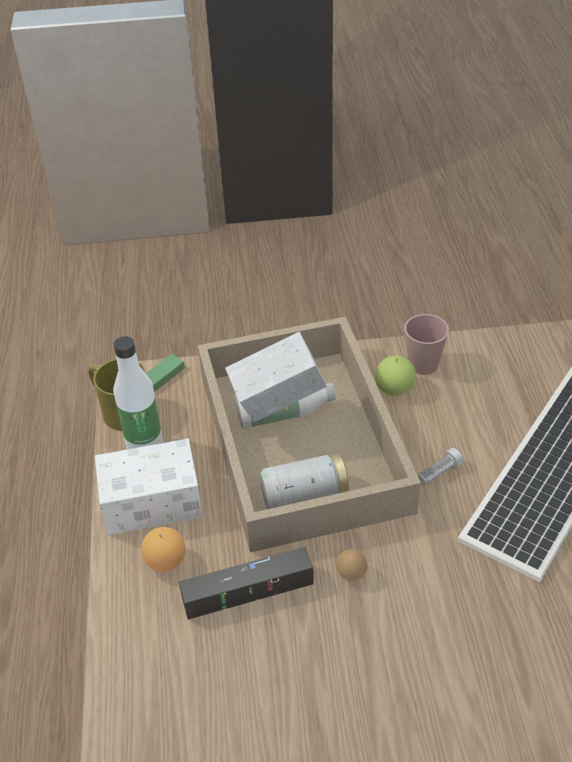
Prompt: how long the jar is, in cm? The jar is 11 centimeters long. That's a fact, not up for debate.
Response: 11 centimeters

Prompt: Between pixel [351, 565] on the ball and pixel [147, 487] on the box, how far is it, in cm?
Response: about 27 centimeters

